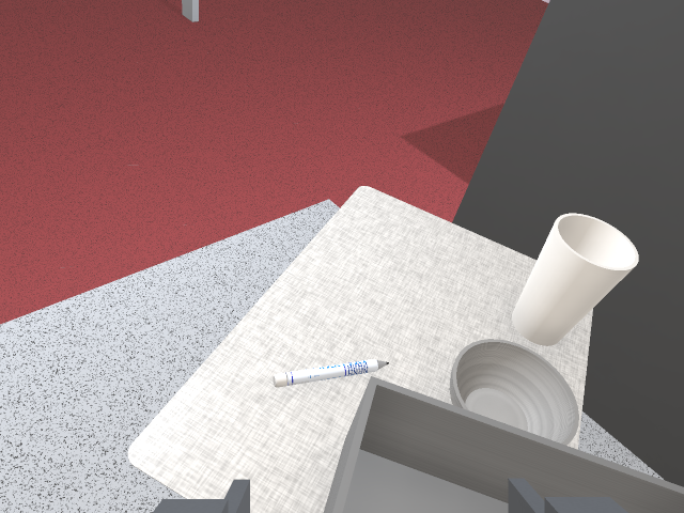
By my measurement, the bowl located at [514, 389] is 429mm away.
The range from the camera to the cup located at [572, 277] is 422mm.
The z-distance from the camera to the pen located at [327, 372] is 404mm.
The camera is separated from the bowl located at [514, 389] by 429mm.
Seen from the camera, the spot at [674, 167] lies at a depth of 644mm.
